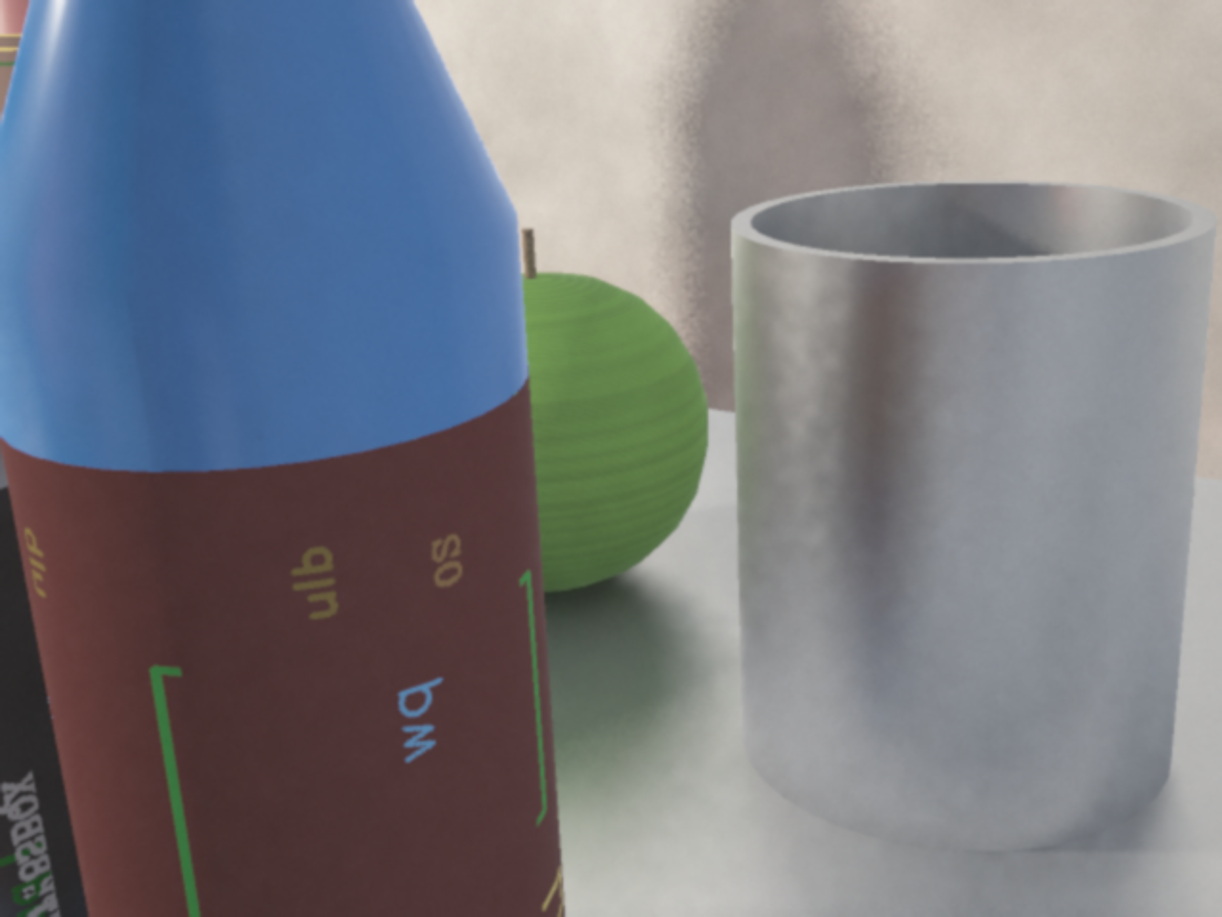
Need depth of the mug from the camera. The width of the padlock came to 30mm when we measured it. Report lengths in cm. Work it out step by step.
Real span ≈ 6.7 cm
Opposite edges: (737, 515), (1190, 515)
Span in pixels = 1190 - 737 = 453 px
Focal length ≈ 1490 px
Distance = focal length × real span / span in pixels = 1490 × 6.7 / 453 = 22.0 cm
